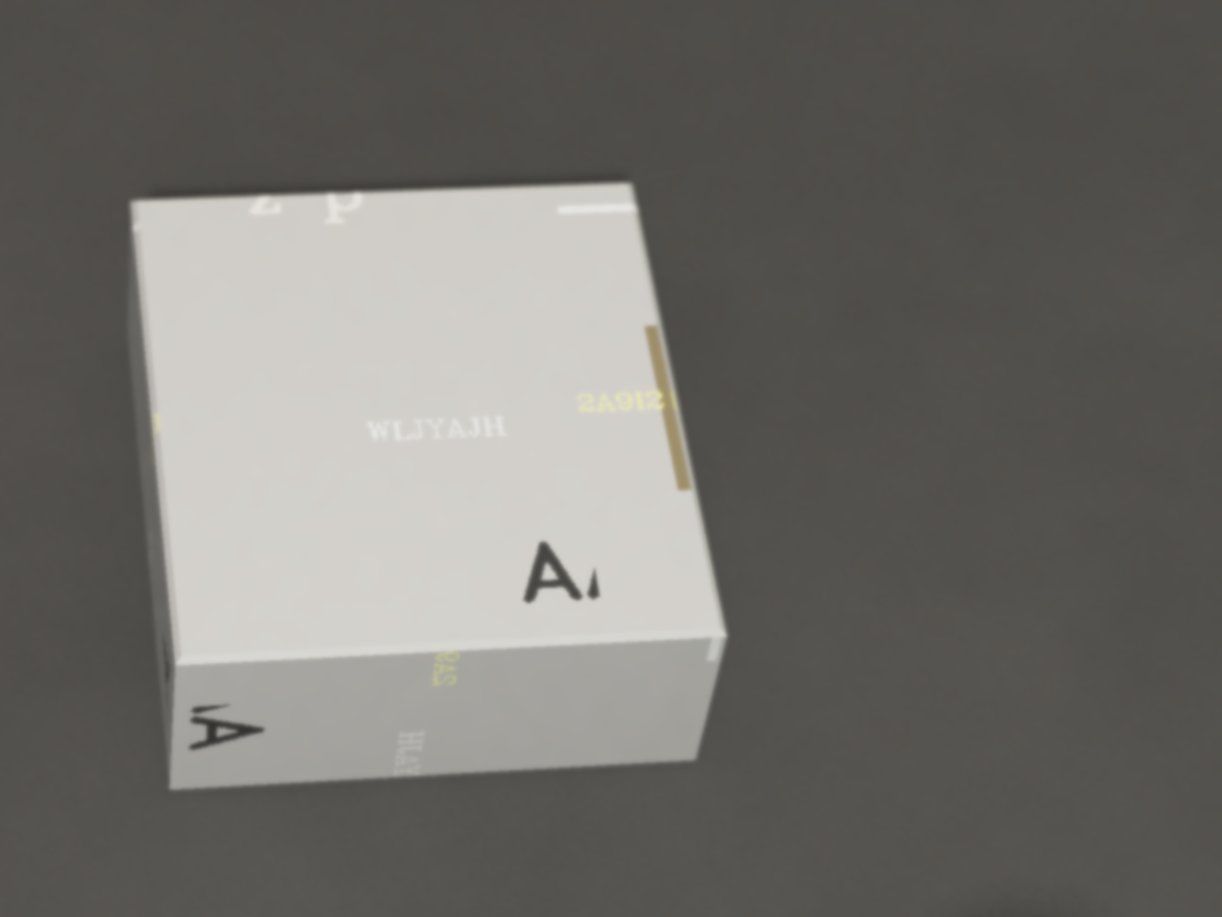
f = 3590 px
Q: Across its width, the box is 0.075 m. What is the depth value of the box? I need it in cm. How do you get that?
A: Physical span ~ 7.5 cm (your figure)
Opposite edges: (144, 495), (688, 465)
Apparent span = sqrt((688 - 144)**2 + (495 - 465)**2) = 545 px
Distance = focal length * physical span / apparent span = 3590 * 7.5 / 545 = 49.4 cm
